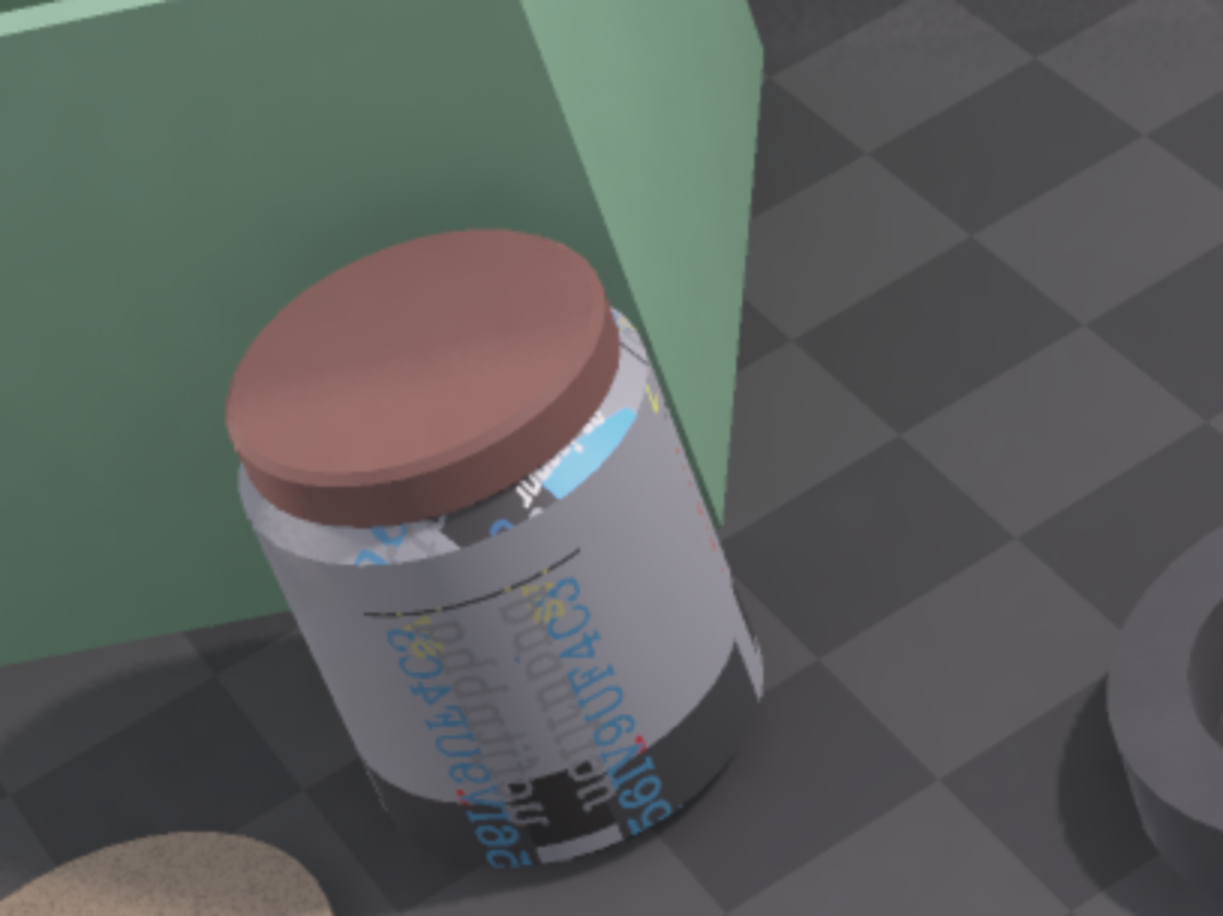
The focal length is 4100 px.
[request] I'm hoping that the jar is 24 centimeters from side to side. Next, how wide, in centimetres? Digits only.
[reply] 8.6
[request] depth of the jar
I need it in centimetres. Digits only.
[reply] 82.5
